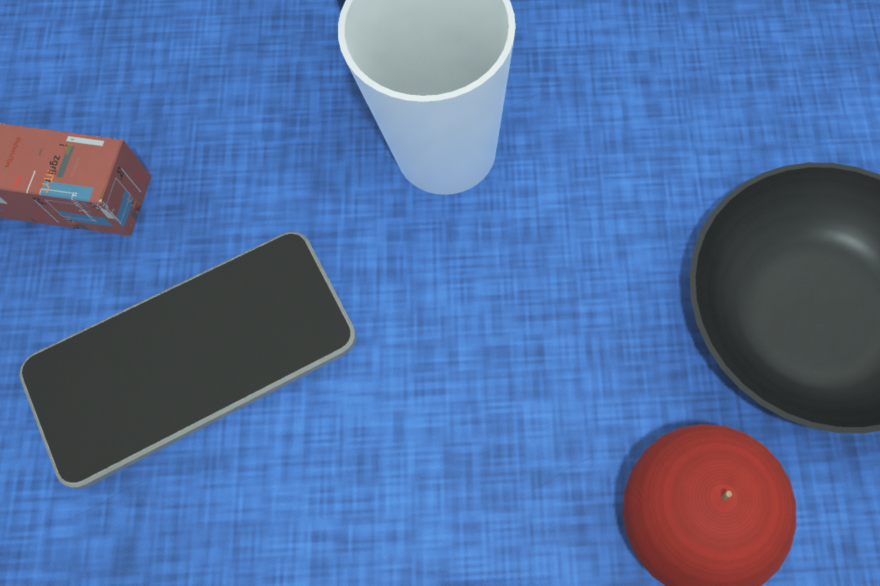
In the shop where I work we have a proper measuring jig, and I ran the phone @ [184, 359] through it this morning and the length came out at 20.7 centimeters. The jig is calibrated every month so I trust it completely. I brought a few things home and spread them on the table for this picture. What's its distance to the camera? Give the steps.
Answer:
Physical size ≈ 20.7 cm (your figure)
Opposite edges: (39, 430), (330, 285)
Apparent size = sqrt((330 - 39)^2 + (430 - 285)^2) = 325 px
Focal length ≈ 930 px
Depth = focal length * physical size / apparent size = 930 * 20.7 / 325 = 59.2 cm
